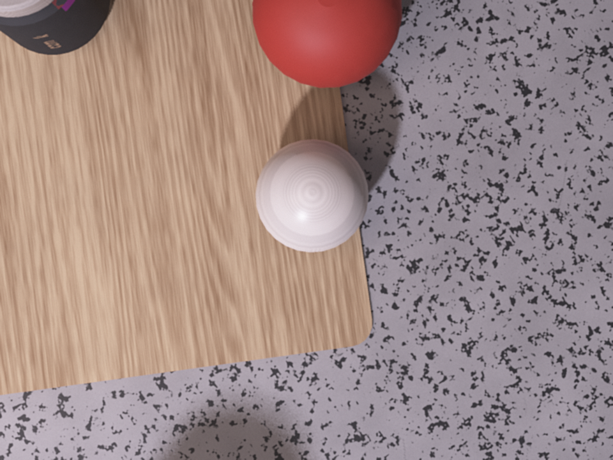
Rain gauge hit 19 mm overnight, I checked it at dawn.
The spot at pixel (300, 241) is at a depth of 524 mm.
